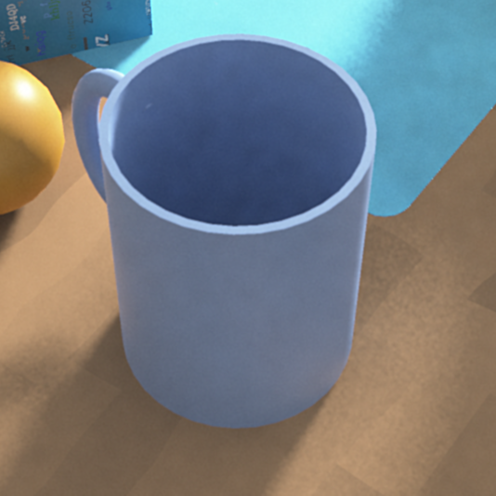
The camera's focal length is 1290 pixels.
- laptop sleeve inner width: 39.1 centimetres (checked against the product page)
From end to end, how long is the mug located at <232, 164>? about 14 centimetres
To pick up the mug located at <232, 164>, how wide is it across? about 8.8 centimetres
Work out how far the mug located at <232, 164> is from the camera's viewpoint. about 48.5 centimetres
